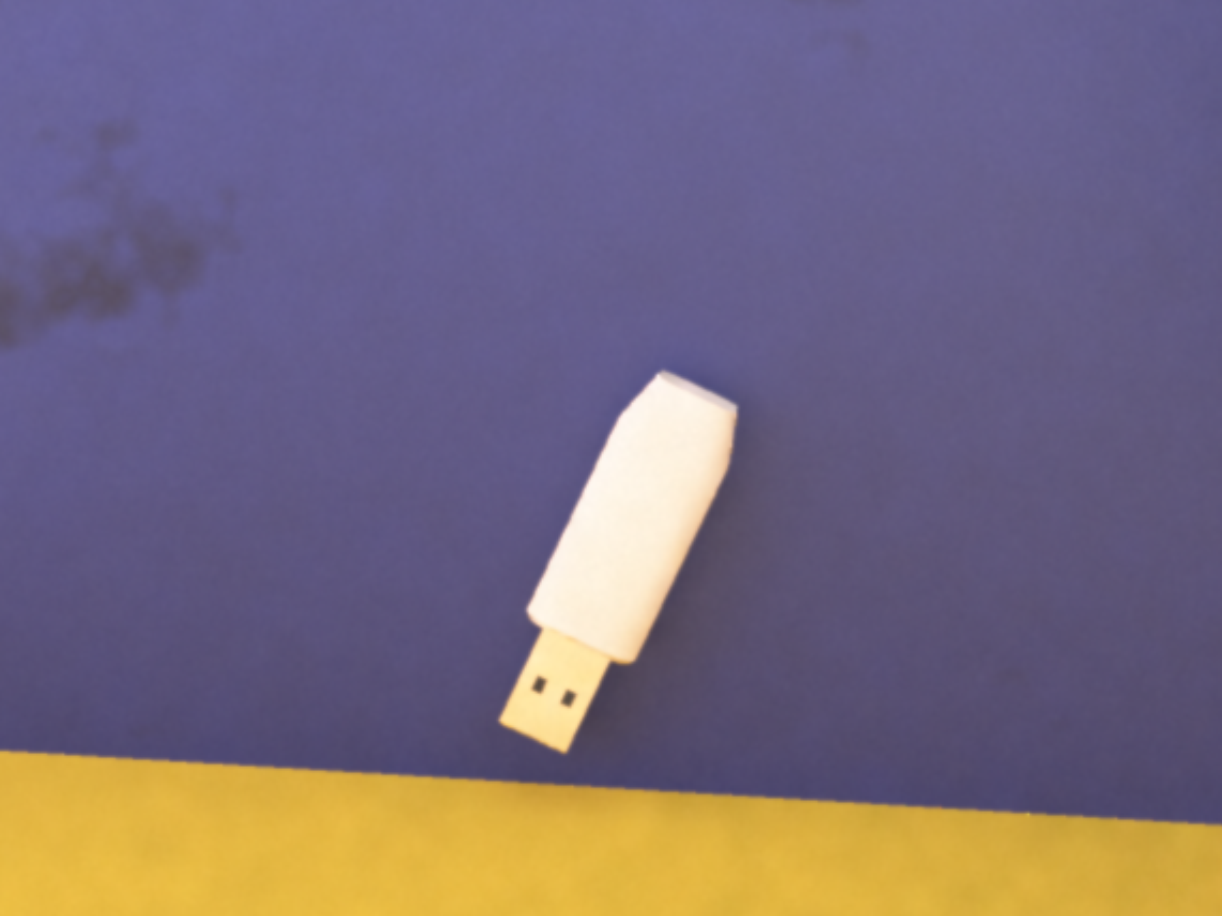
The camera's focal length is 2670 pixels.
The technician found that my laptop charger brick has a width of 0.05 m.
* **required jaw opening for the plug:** 0.012 m
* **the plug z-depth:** 0.289 m
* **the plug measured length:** 0.043 m
